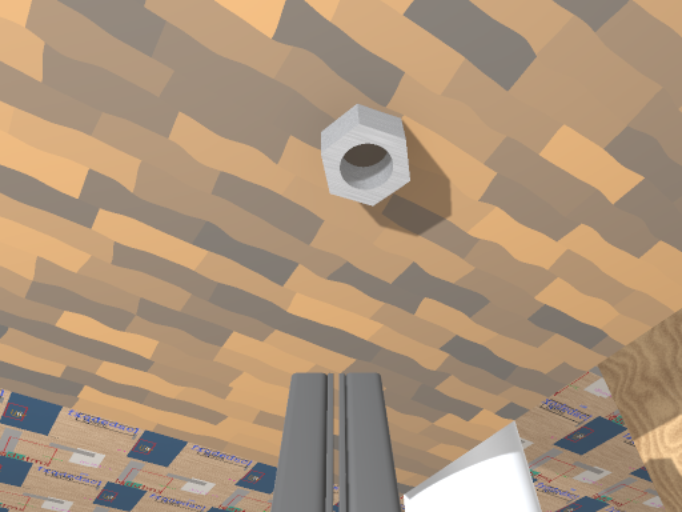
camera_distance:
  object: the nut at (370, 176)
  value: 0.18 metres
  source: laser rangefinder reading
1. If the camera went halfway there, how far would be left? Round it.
0.09 metres.
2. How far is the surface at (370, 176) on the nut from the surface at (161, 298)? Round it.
0.11 metres.
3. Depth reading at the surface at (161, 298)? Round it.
0.22 metres.
